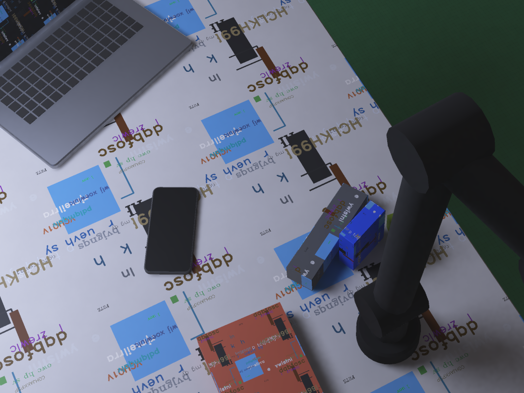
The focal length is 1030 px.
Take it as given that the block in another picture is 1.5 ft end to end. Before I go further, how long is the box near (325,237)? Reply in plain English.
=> Along its longest axis, the box near (325,237) measures 0.6 ft.
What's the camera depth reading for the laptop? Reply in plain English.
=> The z-distance from the camera to the laptop is 5.8 ft.
